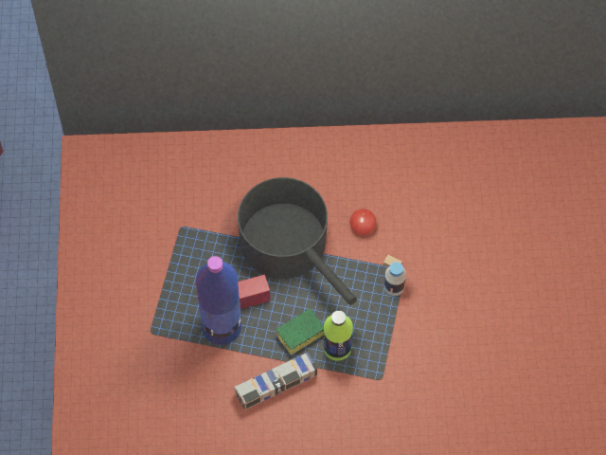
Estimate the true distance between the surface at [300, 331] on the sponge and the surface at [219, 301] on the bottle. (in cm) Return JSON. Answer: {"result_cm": 25}
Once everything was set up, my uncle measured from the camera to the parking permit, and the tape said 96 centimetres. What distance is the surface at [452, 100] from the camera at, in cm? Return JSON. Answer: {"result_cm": 397}
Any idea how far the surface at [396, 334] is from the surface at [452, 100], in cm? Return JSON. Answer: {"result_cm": 63}
